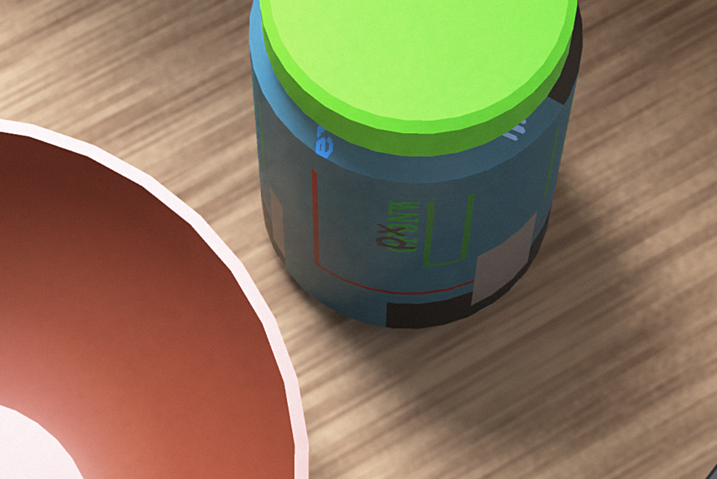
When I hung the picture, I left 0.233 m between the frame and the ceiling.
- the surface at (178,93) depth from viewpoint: 0.606 m
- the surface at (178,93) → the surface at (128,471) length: 0.104 m
